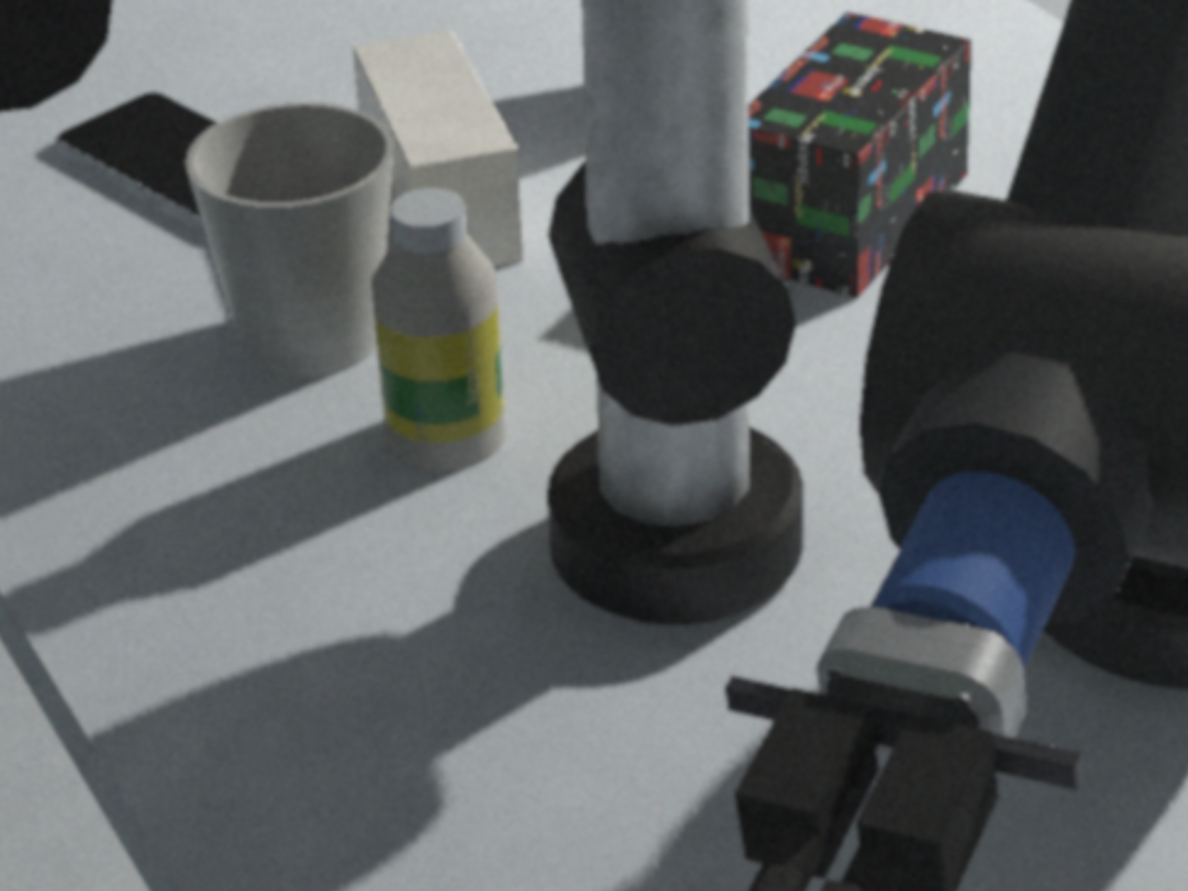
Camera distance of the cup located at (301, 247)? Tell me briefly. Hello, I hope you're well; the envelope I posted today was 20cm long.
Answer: About 121.5cm from the camera.
